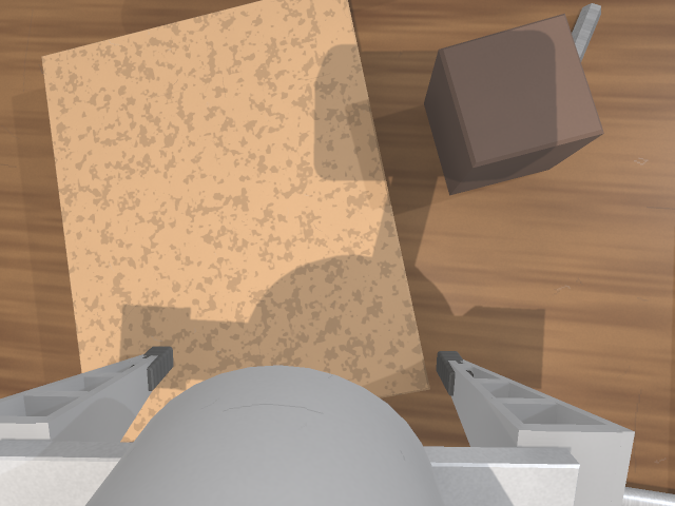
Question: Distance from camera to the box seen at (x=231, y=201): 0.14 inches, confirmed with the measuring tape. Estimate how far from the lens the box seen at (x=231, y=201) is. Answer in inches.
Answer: That 0.14 inches doesn't fit this picture. I'd estimate 6.4 inches.

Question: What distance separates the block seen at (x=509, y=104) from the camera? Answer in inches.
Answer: I'd say 5.2 inches.

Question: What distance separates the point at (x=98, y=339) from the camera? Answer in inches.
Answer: The camera is 6.4 inches from the point at (x=98, y=339).

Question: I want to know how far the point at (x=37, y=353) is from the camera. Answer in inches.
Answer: 7.3 inches or so.

